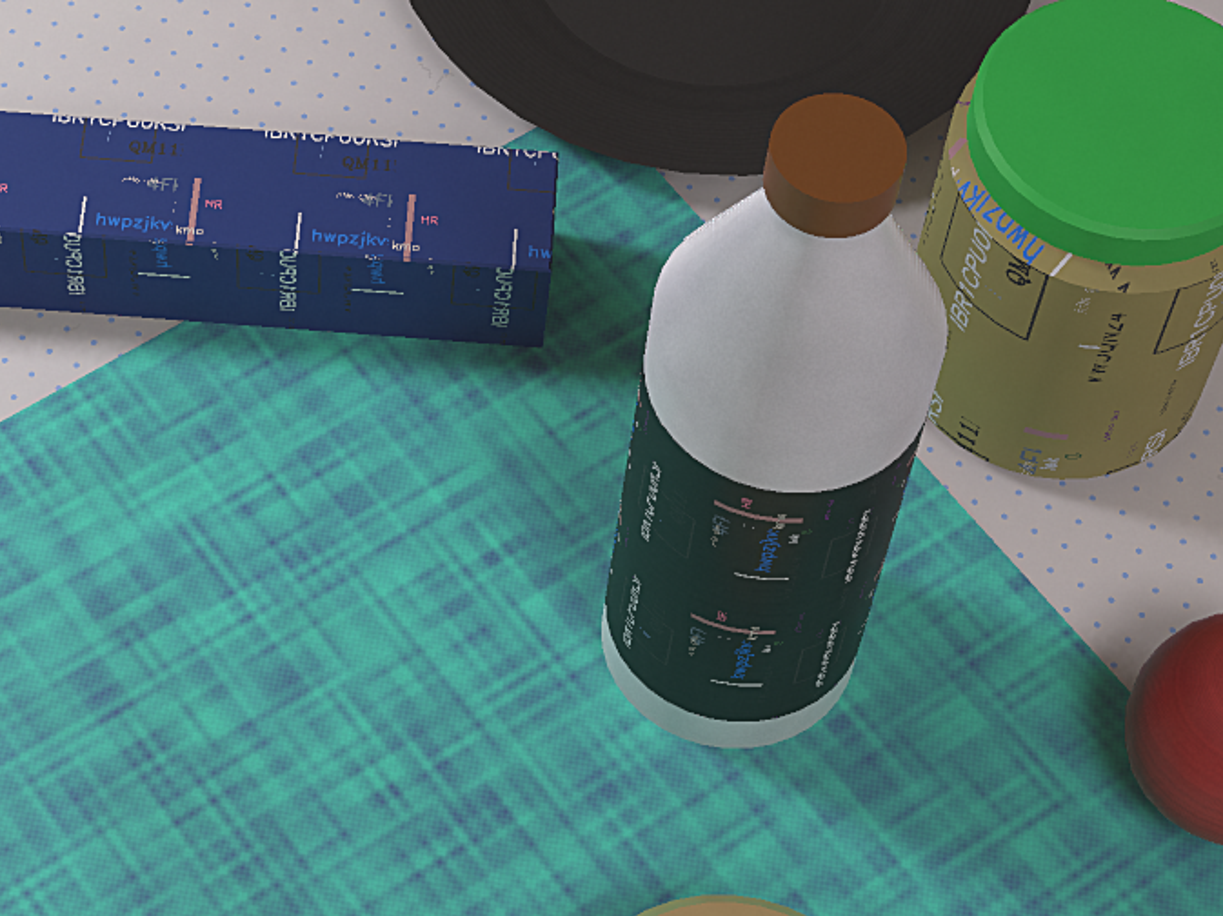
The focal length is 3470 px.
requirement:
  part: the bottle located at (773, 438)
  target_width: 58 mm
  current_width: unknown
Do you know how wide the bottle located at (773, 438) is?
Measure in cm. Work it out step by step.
Distance ≈ 82.3 cm
Opposite edges: (640, 380), (913, 458)
Apparent size = sqrt((913 - 640)^2 + (458 - 380)^2) = 284 px
Physical size = distance * apparent size / focal length = 82.3 * 284 / 3470 = 6.7 cm
